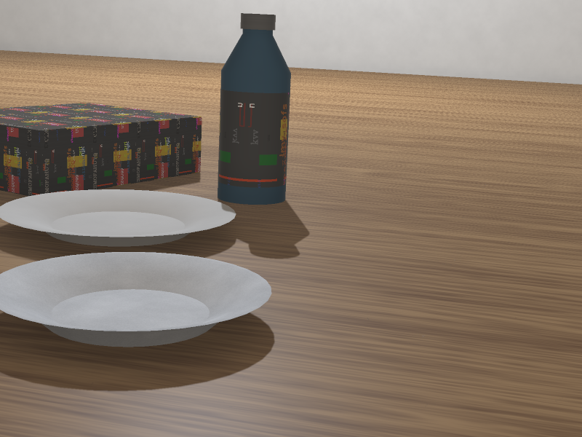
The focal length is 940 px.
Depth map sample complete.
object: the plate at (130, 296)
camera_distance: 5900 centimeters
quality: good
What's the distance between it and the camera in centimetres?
It looks closer to 51.5 centimeters, so I'd double-check that 5900 centimeters.
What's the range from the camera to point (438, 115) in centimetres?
I'd say 173.2 centimeters.
